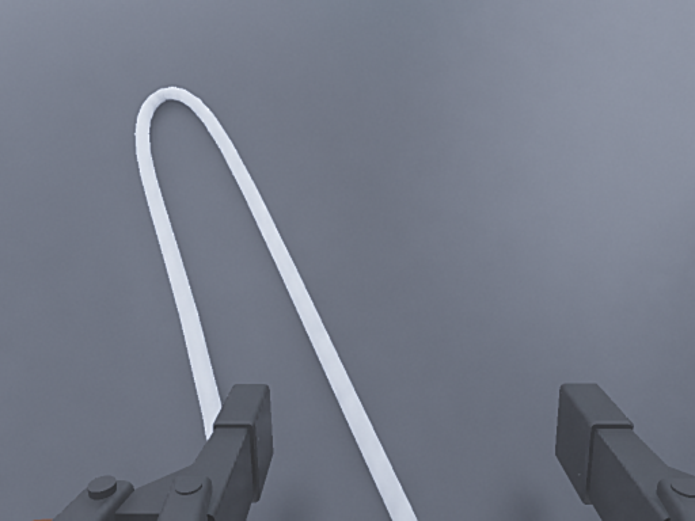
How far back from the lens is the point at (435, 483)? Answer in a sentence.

The point at (435, 483) sits 15.8 centimeters from the camera.

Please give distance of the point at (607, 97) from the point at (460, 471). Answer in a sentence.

The Euclidean distance from the point at (607, 97) to the point at (460, 471) measures 20.2 centimeters.

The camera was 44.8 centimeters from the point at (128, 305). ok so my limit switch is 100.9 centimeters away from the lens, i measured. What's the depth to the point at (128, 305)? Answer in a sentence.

The point at (128, 305) is at a depth of 44.8 centimeters.

